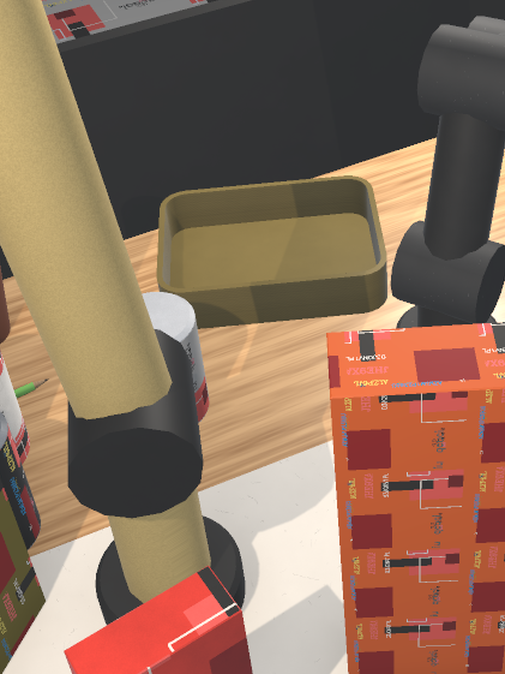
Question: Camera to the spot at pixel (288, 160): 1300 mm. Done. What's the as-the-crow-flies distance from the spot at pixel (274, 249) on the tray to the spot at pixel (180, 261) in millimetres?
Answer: 98 mm

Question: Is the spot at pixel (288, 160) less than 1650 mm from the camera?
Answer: yes

